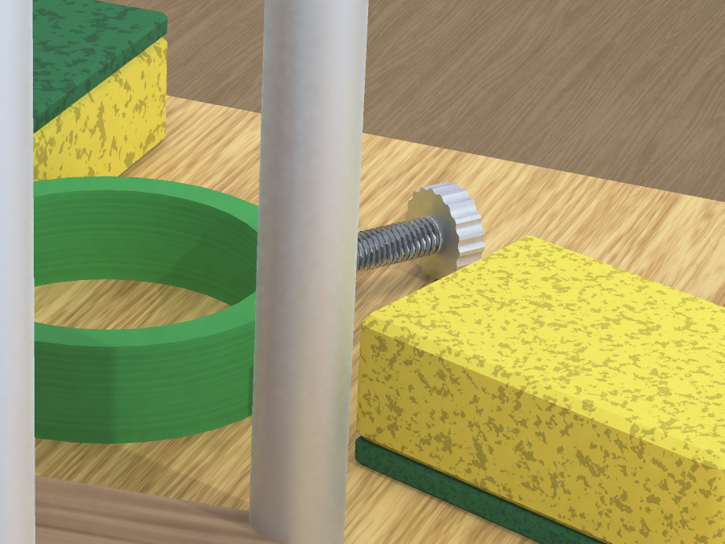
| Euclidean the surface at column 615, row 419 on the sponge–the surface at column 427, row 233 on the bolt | 14 centimetres |
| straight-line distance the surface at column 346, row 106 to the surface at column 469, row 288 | 9.7 centimetres |
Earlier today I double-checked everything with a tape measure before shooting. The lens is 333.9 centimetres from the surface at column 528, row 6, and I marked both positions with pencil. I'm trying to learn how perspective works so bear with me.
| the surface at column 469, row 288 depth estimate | 62.5 centimetres |
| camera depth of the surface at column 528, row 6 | 333.9 centimetres |
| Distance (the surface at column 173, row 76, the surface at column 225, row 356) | 248.6 centimetres |
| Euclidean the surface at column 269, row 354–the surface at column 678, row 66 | 266 centimetres |
